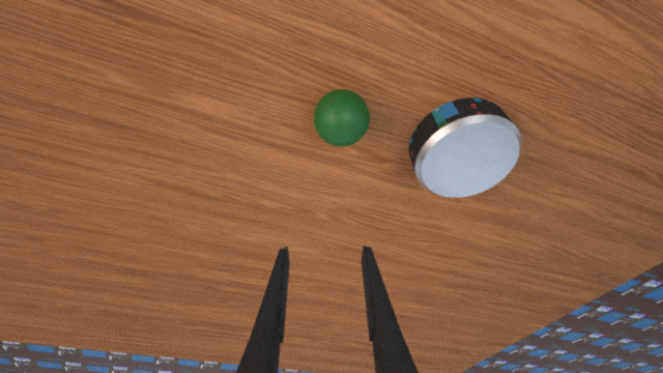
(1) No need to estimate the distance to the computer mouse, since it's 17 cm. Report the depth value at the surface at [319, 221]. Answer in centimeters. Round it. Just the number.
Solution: 36
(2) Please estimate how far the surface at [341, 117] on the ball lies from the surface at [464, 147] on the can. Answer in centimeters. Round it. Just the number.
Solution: 10
